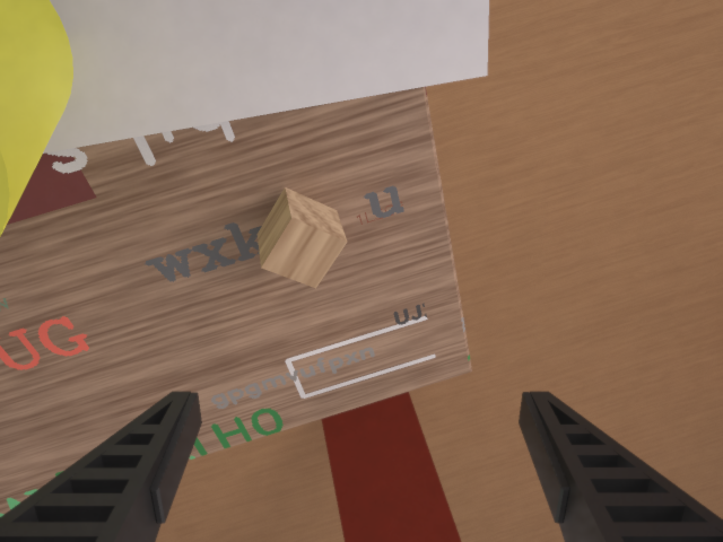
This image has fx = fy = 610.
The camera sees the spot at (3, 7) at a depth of 0.198 meters.
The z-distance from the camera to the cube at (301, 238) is 0.291 meters.
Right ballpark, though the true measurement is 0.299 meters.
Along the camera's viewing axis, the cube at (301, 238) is 0.299 meters out.
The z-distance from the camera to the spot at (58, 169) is 0.288 meters.
